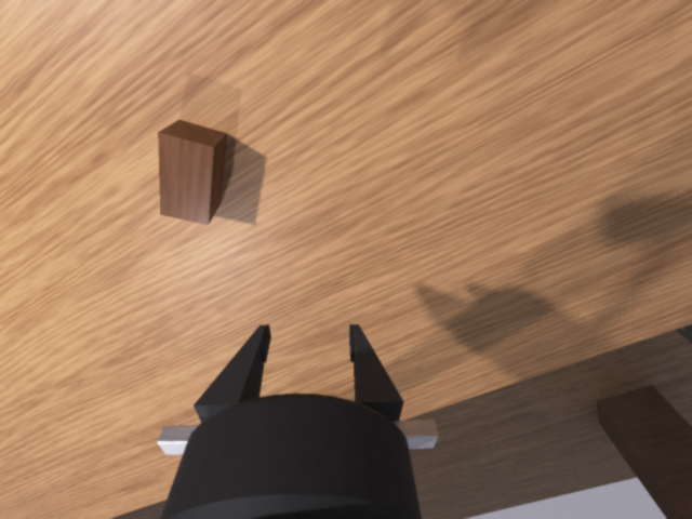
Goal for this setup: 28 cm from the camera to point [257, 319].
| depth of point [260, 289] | 29 cm |
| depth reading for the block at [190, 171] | 19 cm |
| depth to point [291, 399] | 8 cm |
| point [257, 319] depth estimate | 32 cm |
